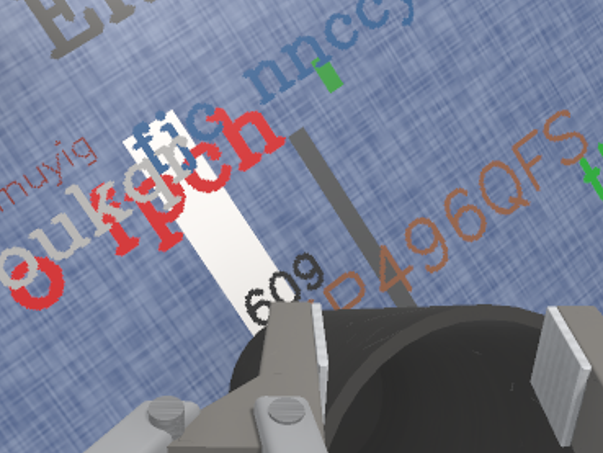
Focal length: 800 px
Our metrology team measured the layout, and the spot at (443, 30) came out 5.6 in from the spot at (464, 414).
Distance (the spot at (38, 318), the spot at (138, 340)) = 1.3 in
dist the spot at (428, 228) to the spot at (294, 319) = 6.8 in
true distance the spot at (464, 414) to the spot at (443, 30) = 5.6 in
